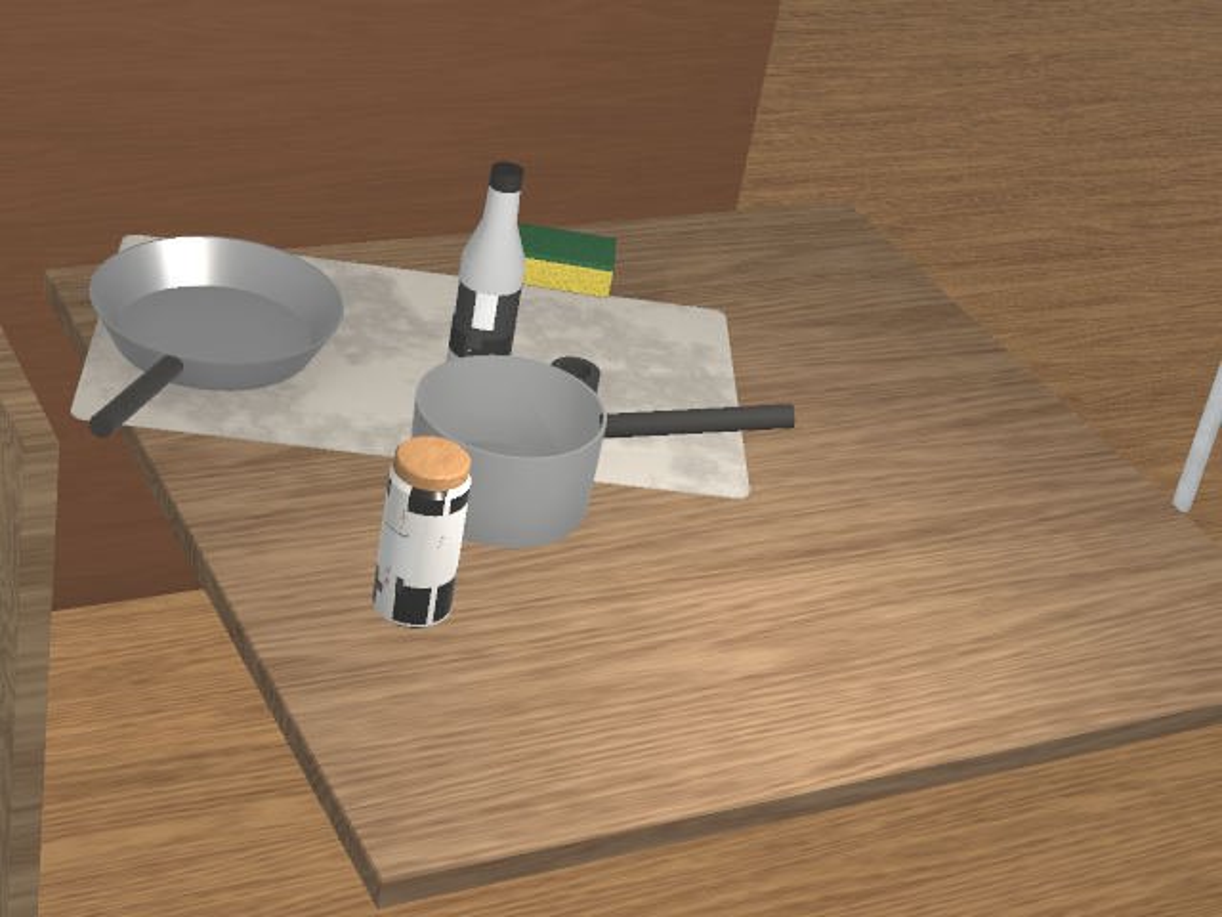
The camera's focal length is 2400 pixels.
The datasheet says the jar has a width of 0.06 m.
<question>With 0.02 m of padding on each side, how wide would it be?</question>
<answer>0.1 m</answer>
